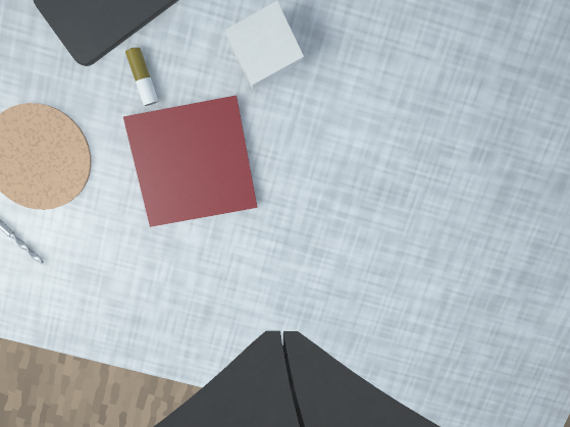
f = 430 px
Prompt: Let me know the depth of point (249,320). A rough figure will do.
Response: The depth is 46 cm.

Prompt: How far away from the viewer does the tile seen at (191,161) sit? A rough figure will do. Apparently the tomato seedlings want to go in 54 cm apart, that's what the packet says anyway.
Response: Around 41 cm.

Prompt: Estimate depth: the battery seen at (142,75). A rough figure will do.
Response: 39 cm, roughly.

